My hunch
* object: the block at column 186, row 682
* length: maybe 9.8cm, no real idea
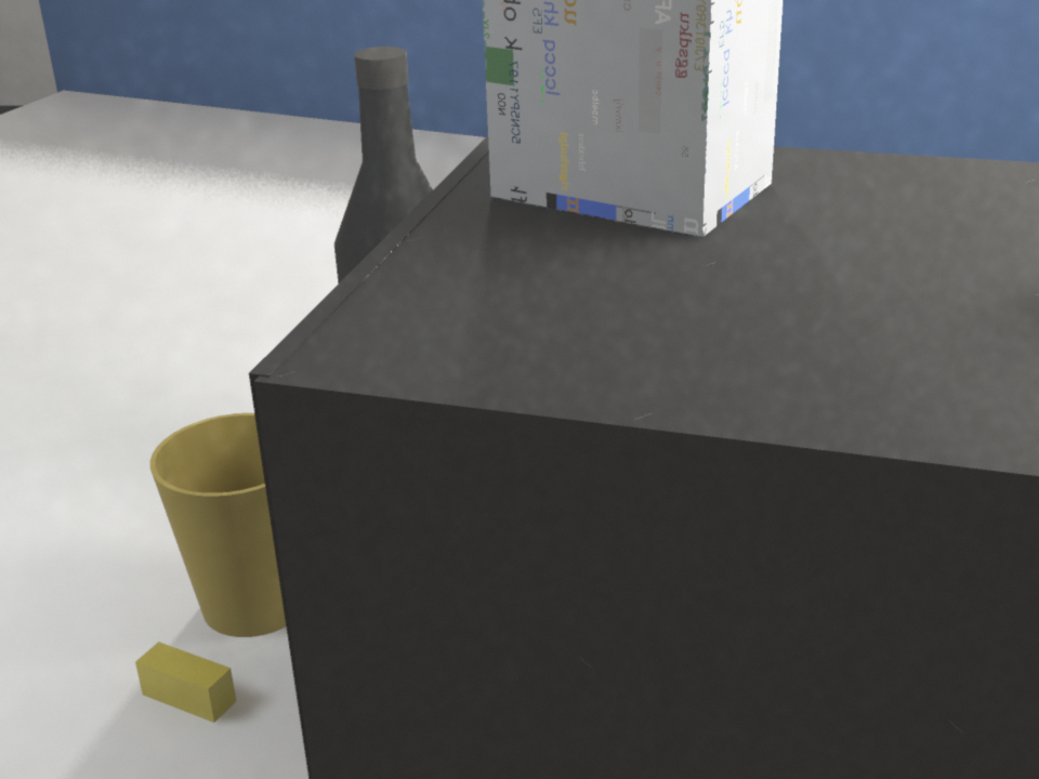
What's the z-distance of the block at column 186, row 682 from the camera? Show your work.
Real size ≈ 5.9 cm
Edges: (135, 661), (236, 701)
Apparent size = √((236 − 135)² + (701 − 661)²) = 109 px
Focal length ≈ 1310 px
Distance from the camera = focal length × real size / apparent size = 1310 × 5.9 / 109 = 70.9 cm
